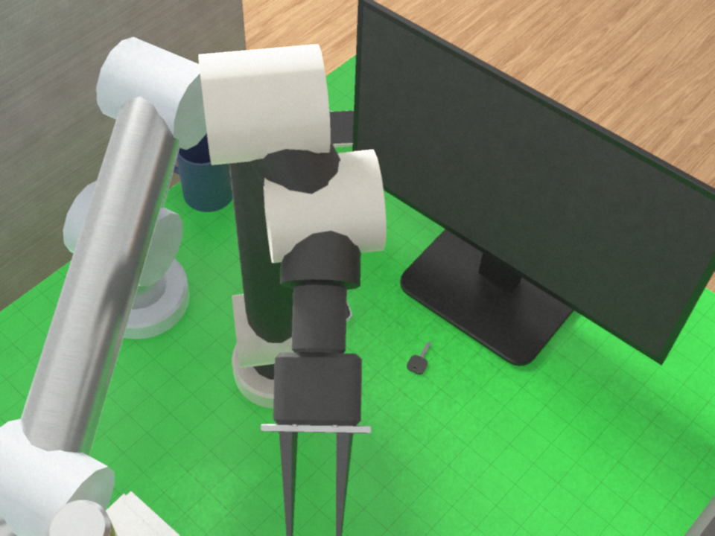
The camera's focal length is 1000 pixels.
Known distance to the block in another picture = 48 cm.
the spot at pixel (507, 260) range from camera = 133 cm.
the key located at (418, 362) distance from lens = 134 cm.
